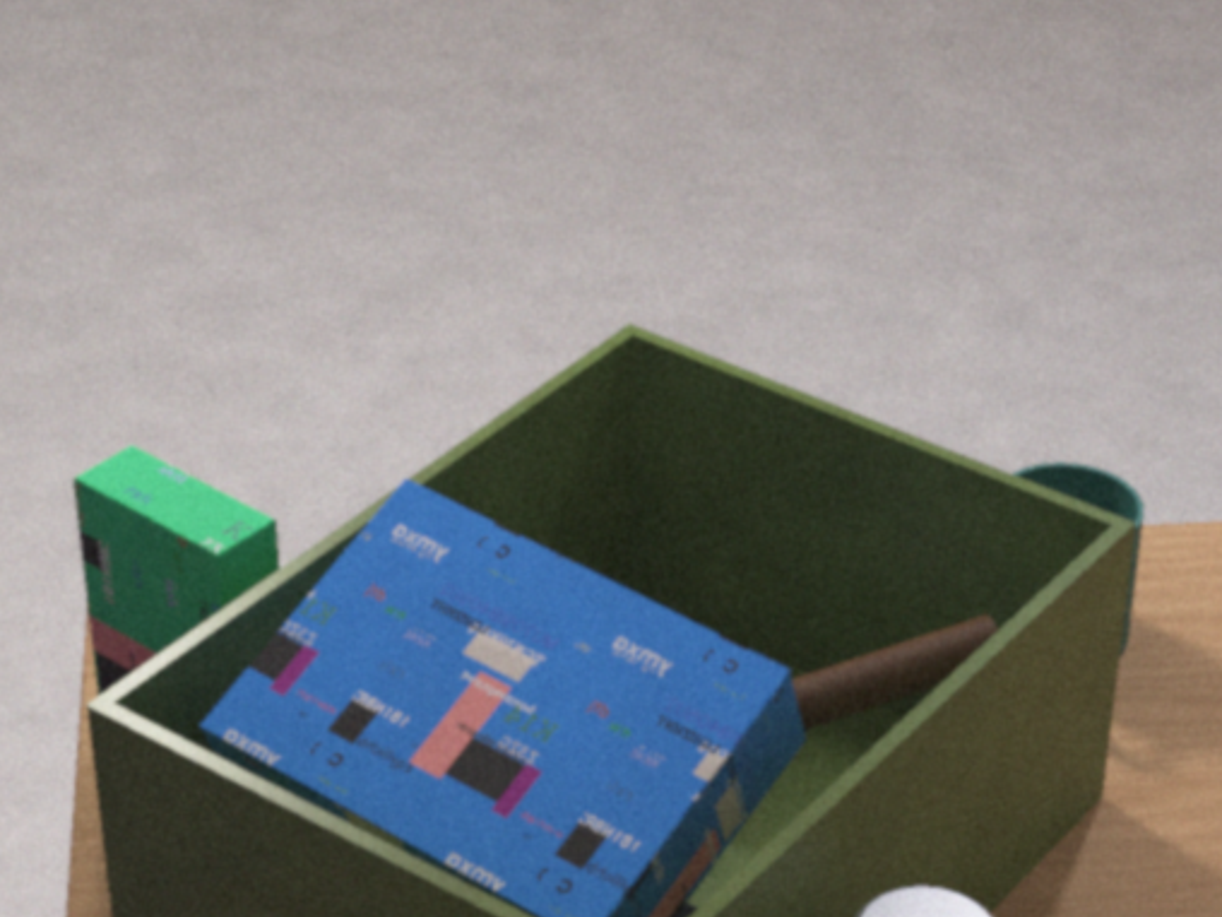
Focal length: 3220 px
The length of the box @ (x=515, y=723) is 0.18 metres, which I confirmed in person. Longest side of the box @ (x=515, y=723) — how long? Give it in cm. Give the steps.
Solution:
Physical size ≈ 18.0 cm (from the question)
No estimate is needed, so the answer is 18.0 cm.
